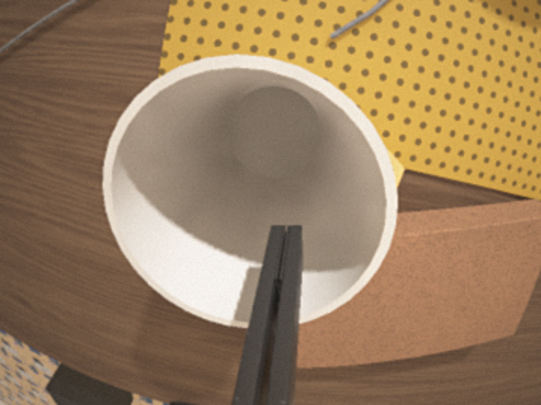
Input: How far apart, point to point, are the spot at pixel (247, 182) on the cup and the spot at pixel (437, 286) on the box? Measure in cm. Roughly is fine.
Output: 14 cm.
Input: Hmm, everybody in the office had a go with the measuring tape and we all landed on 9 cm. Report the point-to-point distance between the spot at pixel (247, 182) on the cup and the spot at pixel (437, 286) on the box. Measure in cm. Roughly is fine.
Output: 9 cm.
